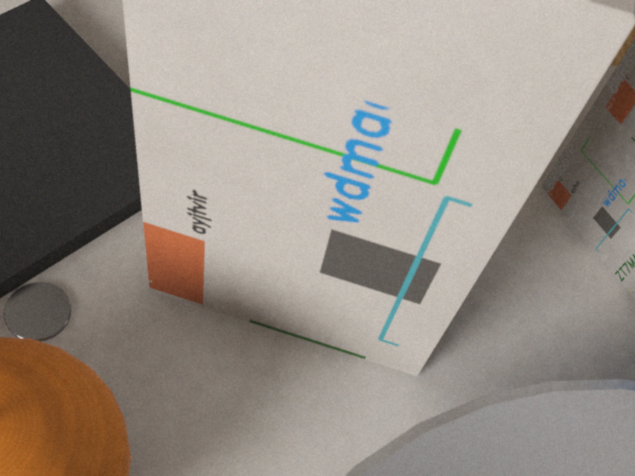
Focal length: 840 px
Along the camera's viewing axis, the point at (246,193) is 8.7 inches out.
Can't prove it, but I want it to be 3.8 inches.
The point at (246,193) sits 8.7 inches from the camera.
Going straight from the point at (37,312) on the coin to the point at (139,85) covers 4.4 inches.
